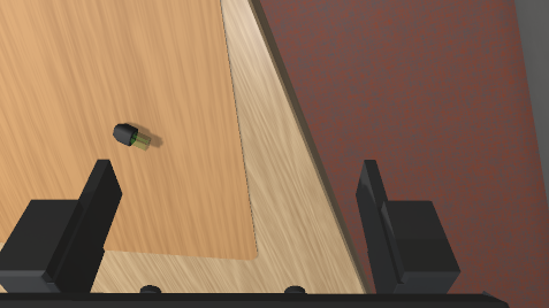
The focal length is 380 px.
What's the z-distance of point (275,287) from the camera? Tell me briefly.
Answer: 41.5 centimetres or so.
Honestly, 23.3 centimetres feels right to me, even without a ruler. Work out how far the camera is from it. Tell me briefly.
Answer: It's 41.5 centimetres away.
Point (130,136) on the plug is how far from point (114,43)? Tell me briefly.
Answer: They're about 8.2 centimetres apart.
